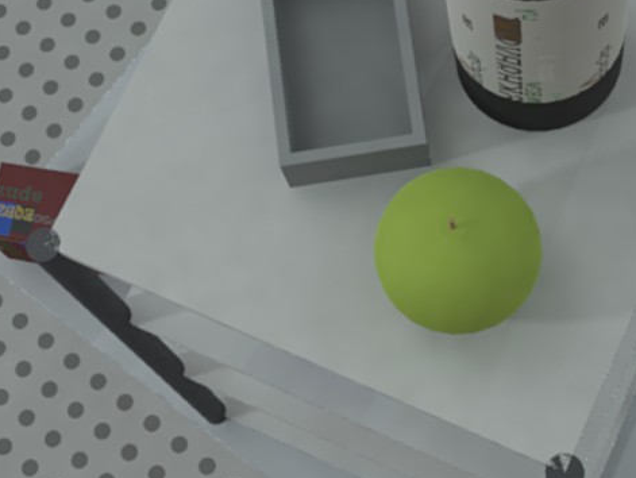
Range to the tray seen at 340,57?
853 millimeters
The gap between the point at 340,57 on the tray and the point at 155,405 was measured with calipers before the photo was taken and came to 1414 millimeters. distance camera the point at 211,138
892 millimeters
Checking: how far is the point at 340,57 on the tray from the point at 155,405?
1414 millimeters
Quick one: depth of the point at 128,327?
1037 millimeters
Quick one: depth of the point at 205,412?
1288 millimeters
